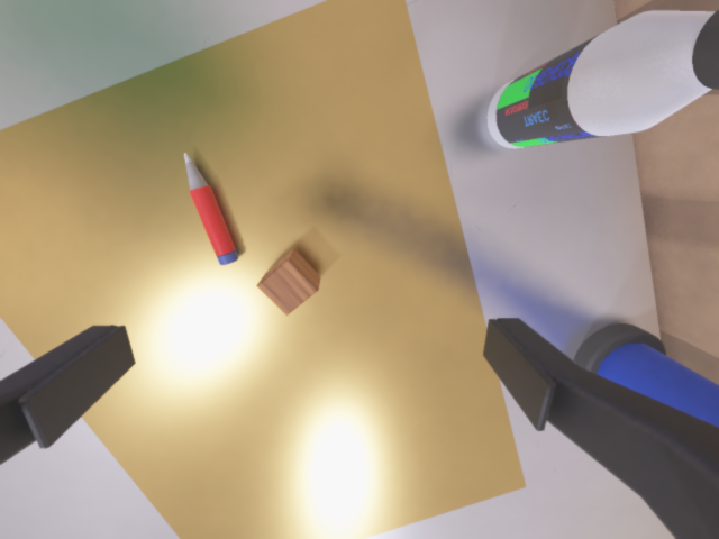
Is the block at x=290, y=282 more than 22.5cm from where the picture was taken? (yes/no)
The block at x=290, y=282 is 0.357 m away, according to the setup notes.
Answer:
Yes
